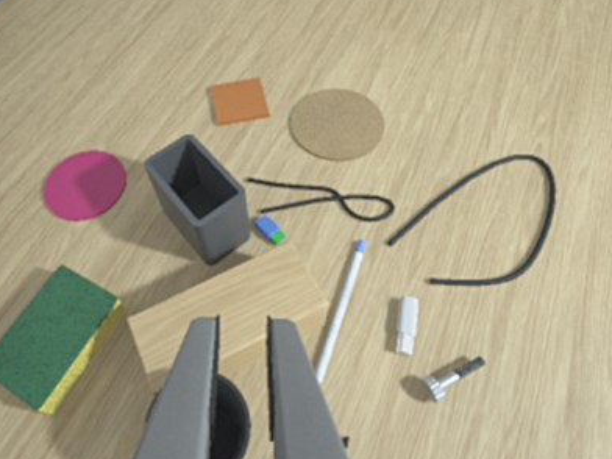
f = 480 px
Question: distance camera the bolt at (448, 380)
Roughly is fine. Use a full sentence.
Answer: The camera is separated from the bolt at (448, 380) by 41 cm.

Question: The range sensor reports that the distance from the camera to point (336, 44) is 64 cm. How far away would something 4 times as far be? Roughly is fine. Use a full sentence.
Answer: It works out to 256 cm.

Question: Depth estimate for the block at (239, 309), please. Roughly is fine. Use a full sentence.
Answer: Along the camera's viewing axis, the block at (239, 309) is 40 cm out.

